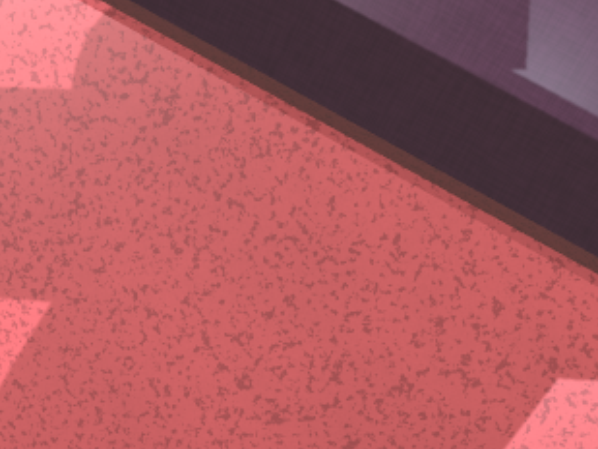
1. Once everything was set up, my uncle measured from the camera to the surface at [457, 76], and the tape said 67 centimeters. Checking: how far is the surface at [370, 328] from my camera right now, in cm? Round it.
approximately 14 centimeters
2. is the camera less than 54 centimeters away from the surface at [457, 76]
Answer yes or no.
no
